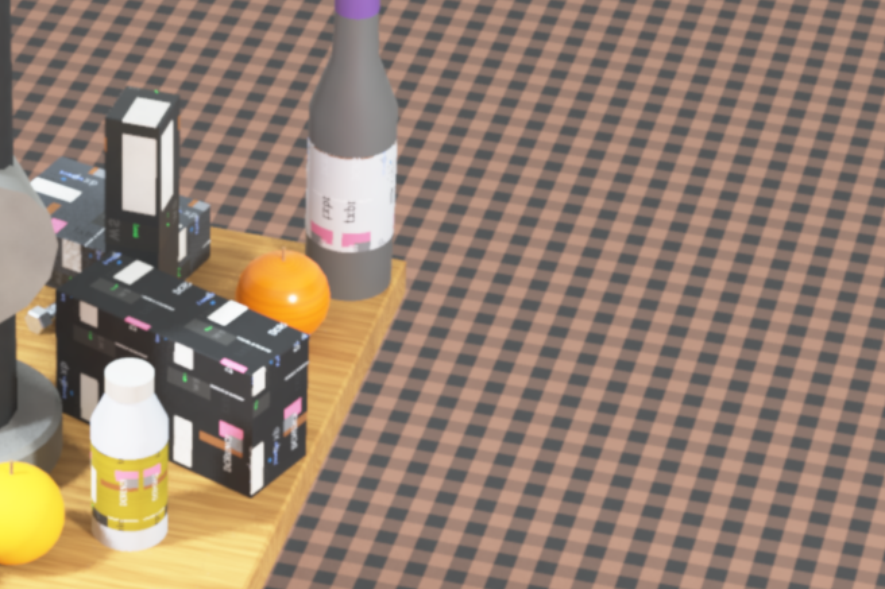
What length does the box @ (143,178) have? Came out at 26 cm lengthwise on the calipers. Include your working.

Real size = 26.0 cm (from the question)
There's nothing to calculate: the length is 26.0 cm.
